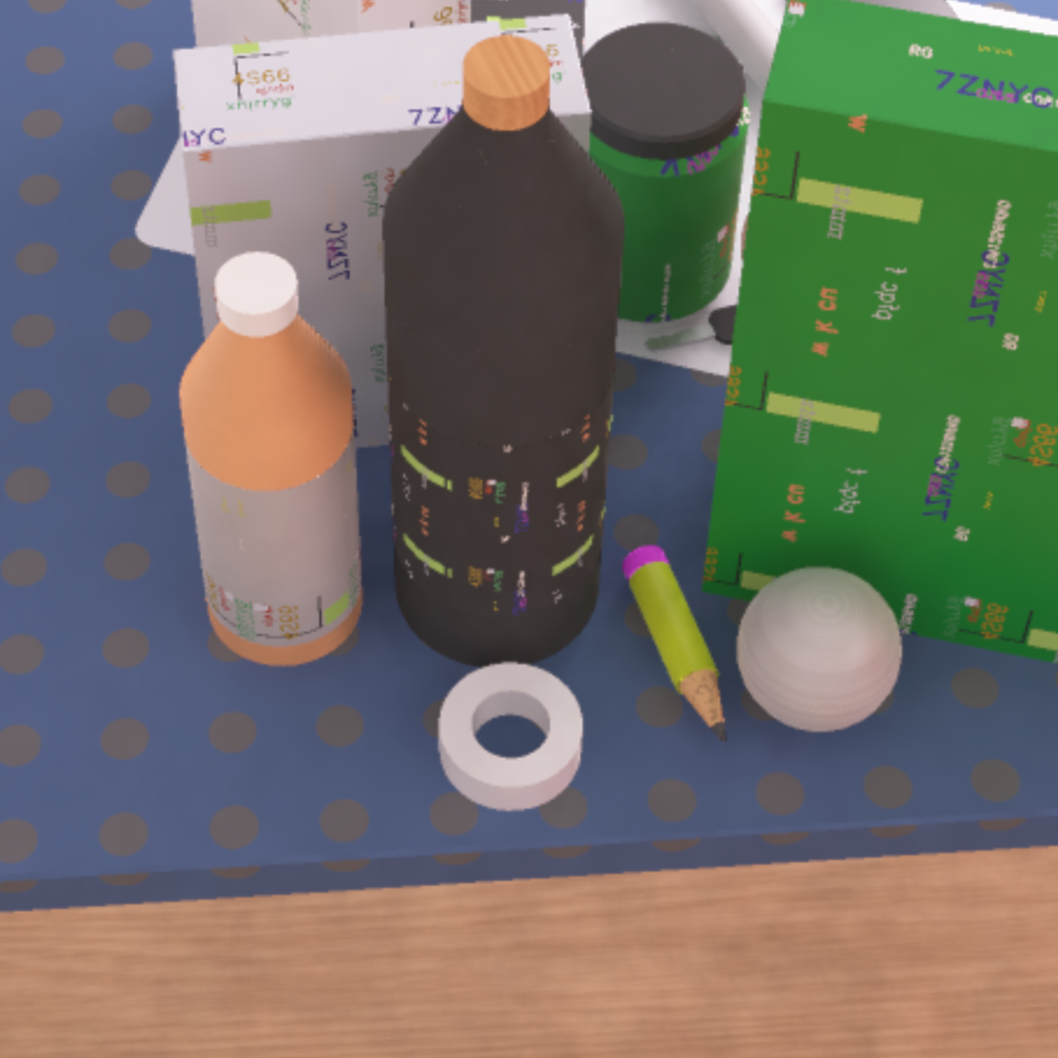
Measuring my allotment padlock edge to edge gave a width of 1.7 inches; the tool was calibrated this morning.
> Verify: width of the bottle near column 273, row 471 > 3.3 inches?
no
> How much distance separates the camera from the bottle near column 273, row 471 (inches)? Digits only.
40
